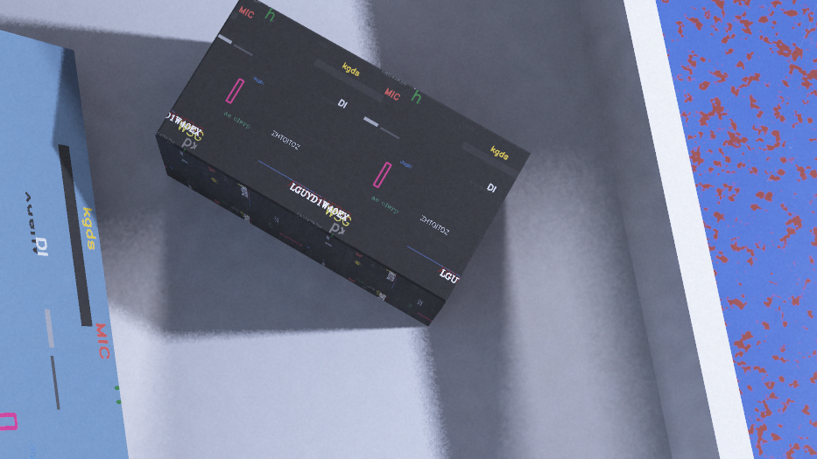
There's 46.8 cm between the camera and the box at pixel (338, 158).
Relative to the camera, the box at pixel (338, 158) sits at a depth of 46.8 cm.
